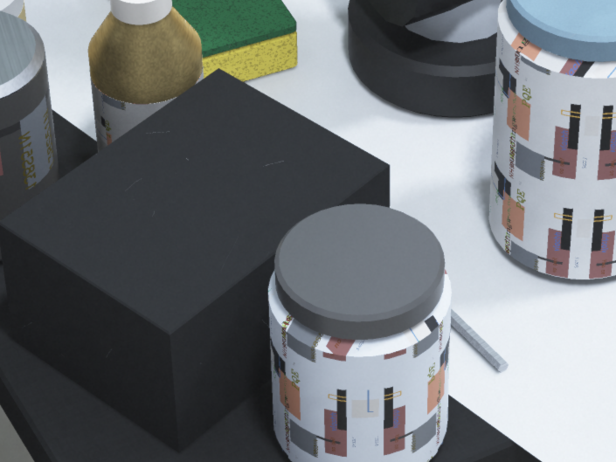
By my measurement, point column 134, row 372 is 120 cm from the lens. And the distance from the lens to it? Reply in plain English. The depth is 120 cm.
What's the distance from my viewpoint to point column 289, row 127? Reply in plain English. It's 126.4 cm away.
